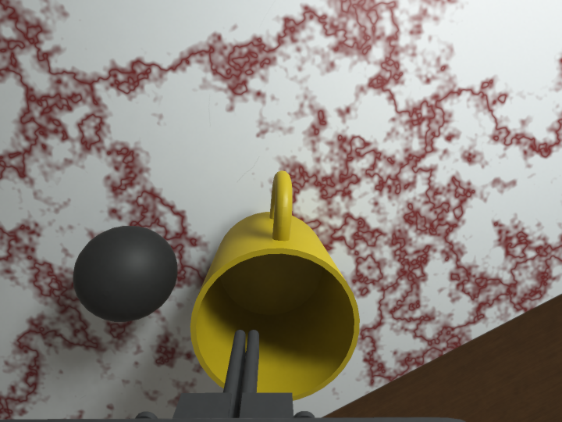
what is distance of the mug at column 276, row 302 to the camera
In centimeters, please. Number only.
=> 27.3
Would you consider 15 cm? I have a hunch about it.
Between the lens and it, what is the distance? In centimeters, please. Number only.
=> 27.3
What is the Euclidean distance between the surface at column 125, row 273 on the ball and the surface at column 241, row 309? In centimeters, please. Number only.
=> 10.3
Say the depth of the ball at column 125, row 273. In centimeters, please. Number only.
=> 19.9
